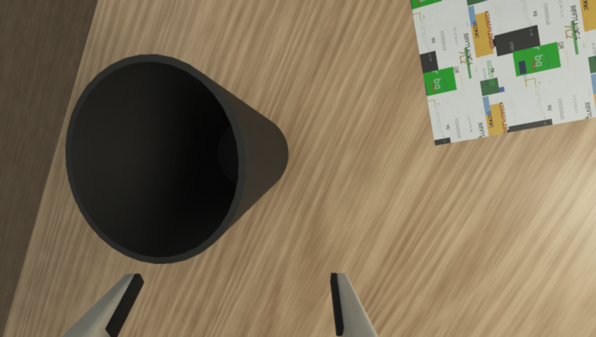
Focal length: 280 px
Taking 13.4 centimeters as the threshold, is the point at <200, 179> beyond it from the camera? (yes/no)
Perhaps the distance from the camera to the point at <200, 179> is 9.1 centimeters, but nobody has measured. Yes.
